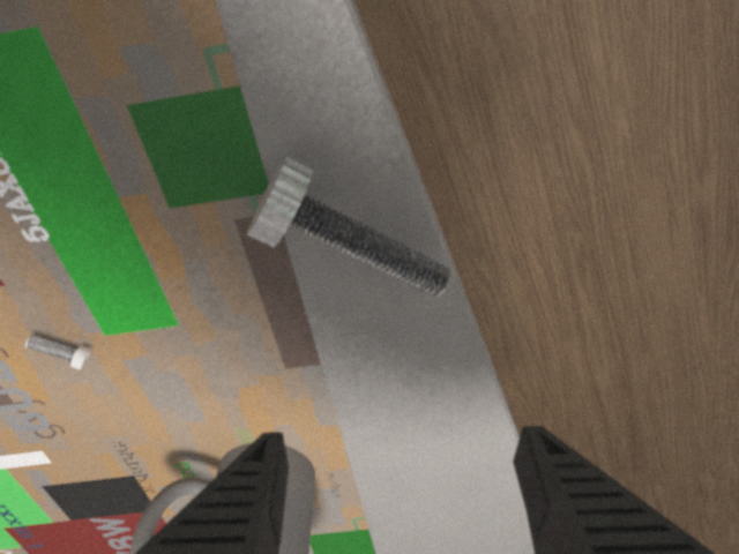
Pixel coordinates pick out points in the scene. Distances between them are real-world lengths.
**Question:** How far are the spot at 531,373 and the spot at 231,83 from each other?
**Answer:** 134.1 centimeters

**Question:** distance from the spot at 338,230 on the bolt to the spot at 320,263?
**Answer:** 4.2 centimeters

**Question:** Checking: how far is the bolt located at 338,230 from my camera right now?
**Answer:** 22.4 centimeters

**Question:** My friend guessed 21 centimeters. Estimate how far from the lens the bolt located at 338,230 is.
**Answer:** 22.4 centimeters

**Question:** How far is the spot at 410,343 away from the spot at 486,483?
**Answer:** 14.4 centimeters

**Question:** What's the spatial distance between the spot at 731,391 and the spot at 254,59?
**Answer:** 169.6 centimeters

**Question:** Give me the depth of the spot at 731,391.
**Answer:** 146.5 centimeters

